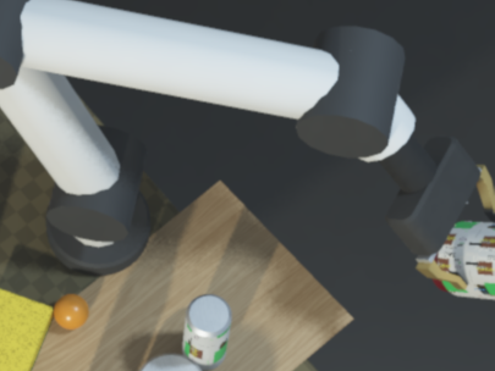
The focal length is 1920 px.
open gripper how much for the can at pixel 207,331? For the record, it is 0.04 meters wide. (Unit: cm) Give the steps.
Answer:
Real size ≈ 4.0 cm (as stated)
Answer: 4.0 cm
